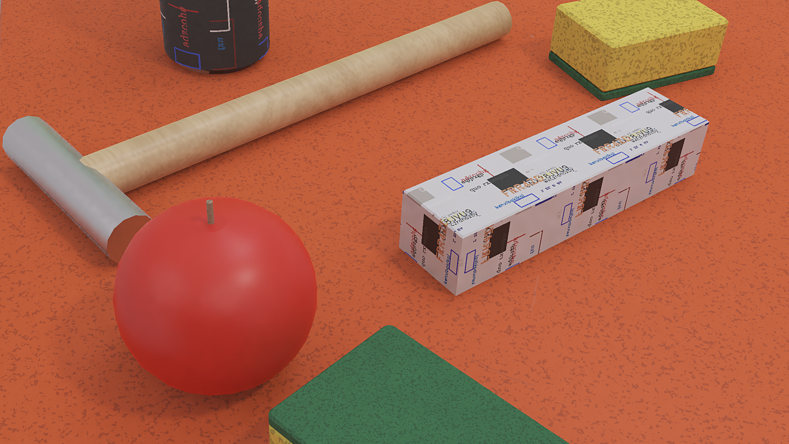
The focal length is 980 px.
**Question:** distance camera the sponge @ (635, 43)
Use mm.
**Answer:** 597 mm

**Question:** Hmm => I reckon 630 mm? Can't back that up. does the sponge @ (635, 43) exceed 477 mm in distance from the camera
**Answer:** yes

